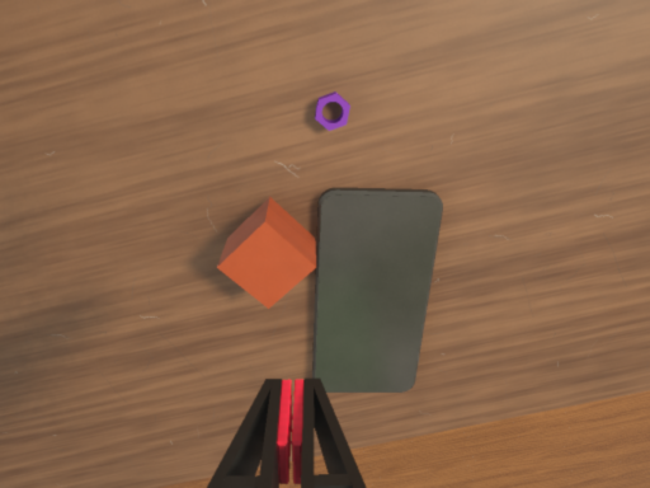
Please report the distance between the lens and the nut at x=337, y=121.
roughly 23.1 centimeters

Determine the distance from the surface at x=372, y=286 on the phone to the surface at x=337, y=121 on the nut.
roughly 10 centimeters

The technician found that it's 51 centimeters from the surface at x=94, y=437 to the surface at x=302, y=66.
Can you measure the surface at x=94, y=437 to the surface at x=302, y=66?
51 centimeters

